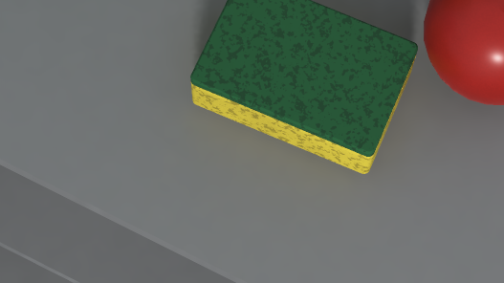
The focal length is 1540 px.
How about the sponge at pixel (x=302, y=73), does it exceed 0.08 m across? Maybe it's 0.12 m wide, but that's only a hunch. Nope
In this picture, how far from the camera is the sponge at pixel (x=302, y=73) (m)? 0.71 m
